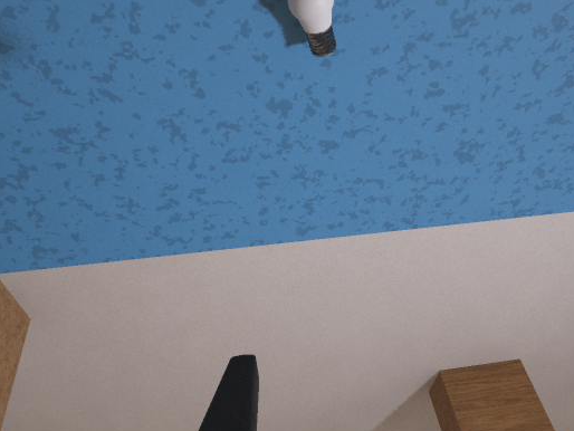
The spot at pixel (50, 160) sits 29.2 cm from the camera.
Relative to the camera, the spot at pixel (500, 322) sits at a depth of 202.9 cm.
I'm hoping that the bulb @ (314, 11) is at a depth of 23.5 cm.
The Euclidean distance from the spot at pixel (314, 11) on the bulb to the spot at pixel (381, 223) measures 20 cm.
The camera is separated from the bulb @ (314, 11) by 21.9 cm.
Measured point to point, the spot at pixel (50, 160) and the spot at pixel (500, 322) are 209 cm apart.
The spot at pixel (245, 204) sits 34.3 cm from the camera.
